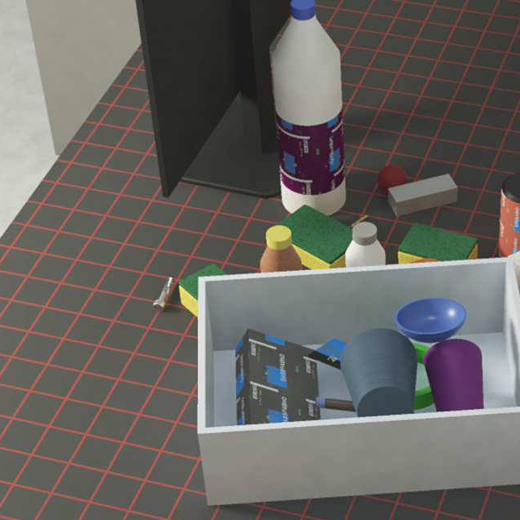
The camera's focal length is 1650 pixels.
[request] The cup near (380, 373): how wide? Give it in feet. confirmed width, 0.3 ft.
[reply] 0.3 ft
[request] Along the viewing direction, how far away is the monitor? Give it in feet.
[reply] 7.5 ft
